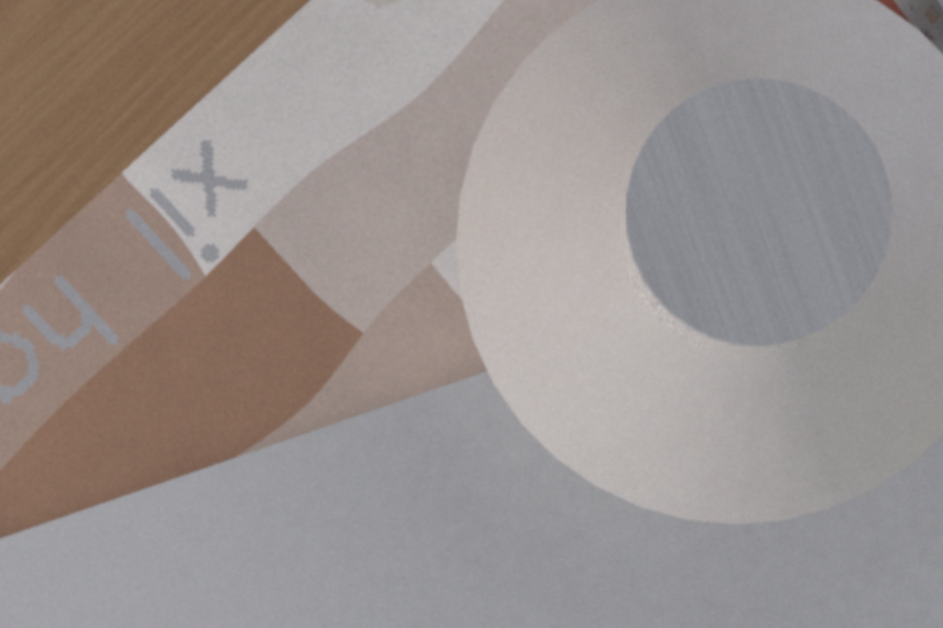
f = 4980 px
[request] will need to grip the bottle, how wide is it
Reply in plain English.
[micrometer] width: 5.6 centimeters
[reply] That's given as 5.6 centimeters.
